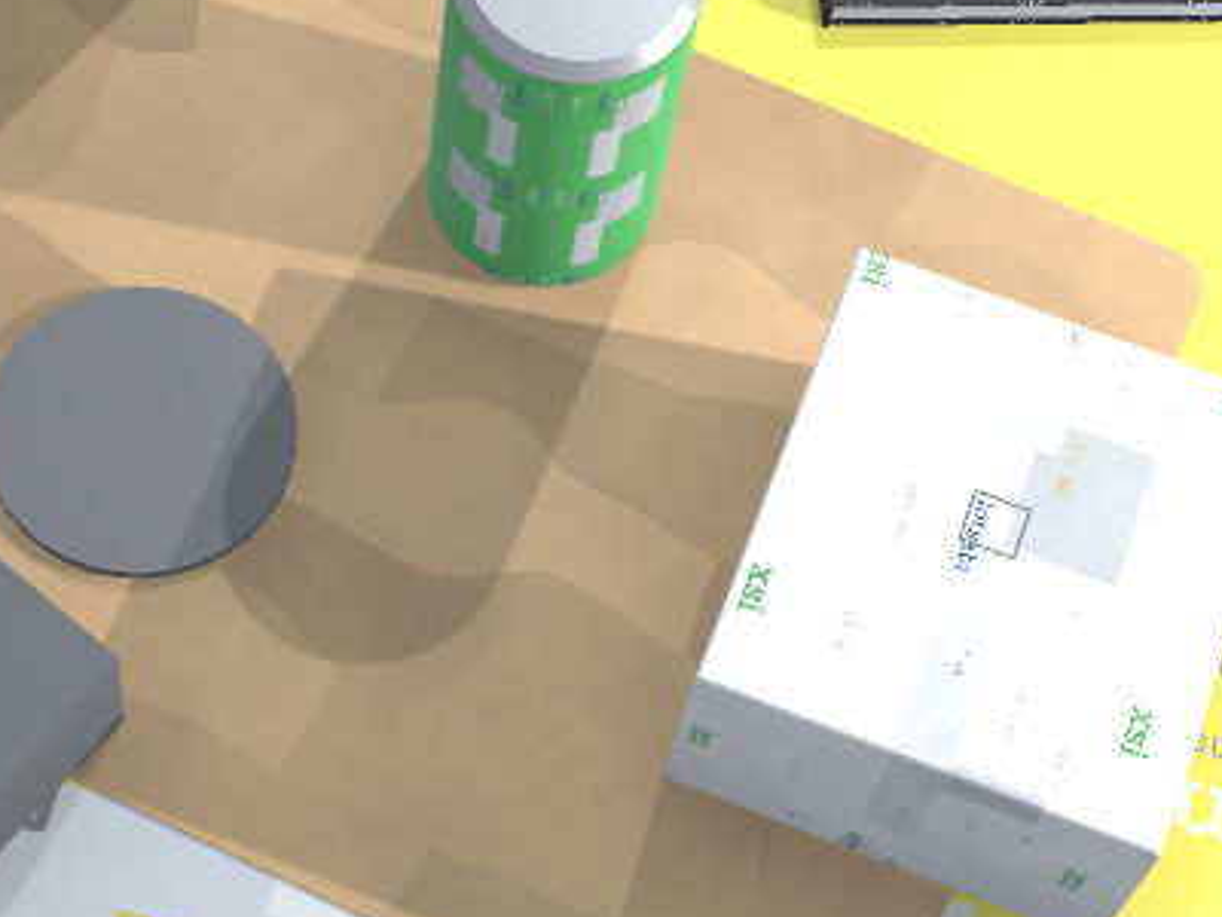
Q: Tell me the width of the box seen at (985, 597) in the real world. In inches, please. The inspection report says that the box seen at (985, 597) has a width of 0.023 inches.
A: Roughly 5 inches. The 0.023 inches figure must have the wrong number or unit.
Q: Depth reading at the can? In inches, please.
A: 36 inches.
